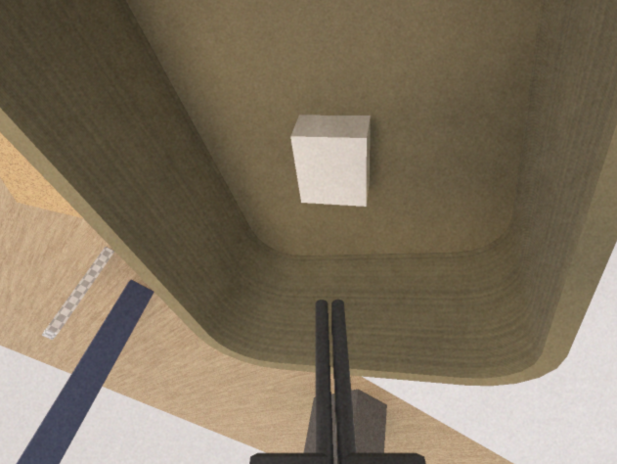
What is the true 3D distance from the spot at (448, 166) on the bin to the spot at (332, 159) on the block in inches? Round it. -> 2 in or so.
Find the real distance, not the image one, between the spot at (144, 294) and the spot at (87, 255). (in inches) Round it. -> Around 13 in, point to point.
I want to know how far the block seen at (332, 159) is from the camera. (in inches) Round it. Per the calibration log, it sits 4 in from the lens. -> Depth: 4 in.
